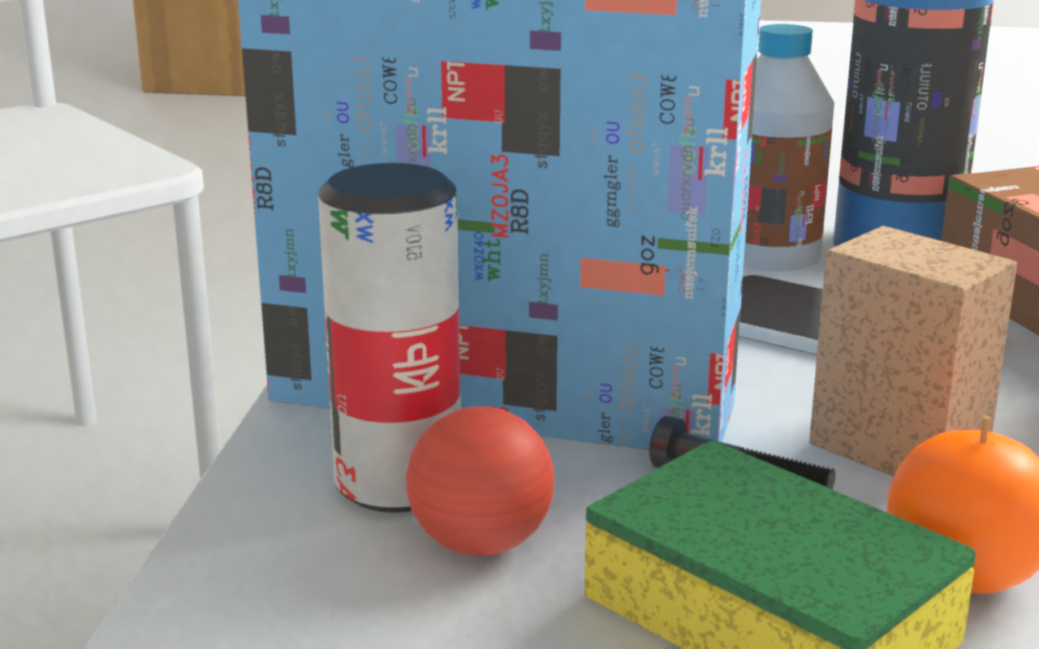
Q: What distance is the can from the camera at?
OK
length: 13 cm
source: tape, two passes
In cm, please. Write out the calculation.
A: Physical size ≈ 13.0 cm, as given
Opposite edges: (386, 163), (395, 511)
Size in pixels = √((395 − 386)² + (511 − 163)²) = 348 px
Focal length ≈ 1440 px
Distance from the camera = focal length × physical size ÷ size in pixels = 1440 × 13.0 ÷ 348 = 53.8 cm
